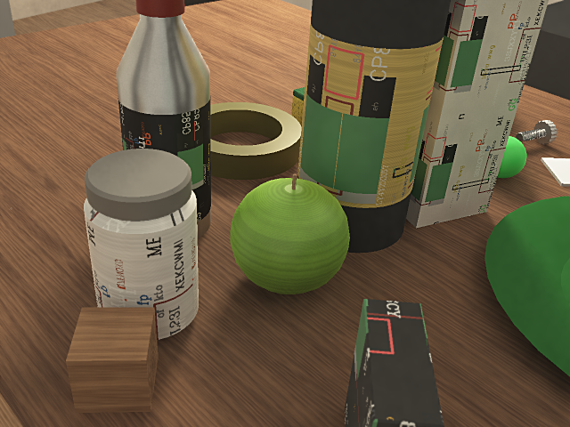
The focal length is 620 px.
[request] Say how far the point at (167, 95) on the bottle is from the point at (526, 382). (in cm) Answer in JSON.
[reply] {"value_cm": 27.8}
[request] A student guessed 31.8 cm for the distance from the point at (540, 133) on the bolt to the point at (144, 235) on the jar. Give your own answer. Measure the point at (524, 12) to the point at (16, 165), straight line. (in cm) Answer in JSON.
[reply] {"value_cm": 42.1}
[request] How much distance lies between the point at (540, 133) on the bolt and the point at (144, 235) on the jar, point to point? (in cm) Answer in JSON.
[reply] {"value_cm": 45.5}
